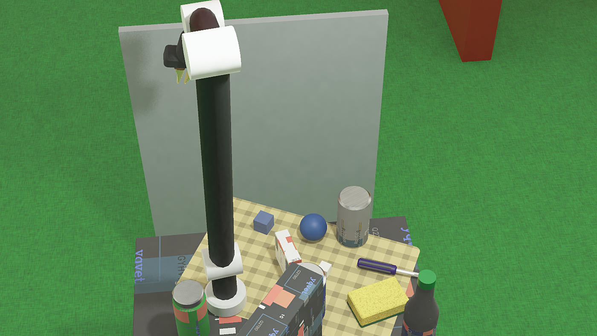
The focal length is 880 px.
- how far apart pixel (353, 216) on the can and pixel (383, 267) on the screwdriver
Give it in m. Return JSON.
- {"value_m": 0.12}
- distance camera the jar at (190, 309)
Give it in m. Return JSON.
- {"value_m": 1.56}
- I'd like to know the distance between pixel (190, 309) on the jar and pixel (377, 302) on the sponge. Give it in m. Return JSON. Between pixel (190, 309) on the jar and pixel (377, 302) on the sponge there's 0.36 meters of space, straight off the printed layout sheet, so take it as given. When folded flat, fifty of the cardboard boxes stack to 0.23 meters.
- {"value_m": 0.36}
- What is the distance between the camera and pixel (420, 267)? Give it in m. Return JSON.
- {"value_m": 2.55}
